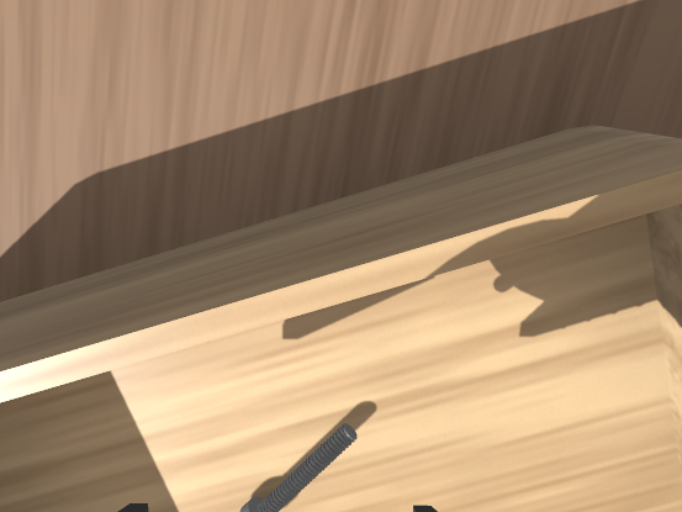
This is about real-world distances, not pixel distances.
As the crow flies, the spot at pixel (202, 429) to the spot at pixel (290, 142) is 91 millimeters.
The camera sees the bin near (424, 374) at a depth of 164 millimeters.
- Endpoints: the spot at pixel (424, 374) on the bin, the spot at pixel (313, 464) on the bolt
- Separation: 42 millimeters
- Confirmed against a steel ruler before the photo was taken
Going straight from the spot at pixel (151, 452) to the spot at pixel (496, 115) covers 140 millimeters.
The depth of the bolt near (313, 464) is 161 millimeters.
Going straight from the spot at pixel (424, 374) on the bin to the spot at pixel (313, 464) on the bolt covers 42 millimeters.
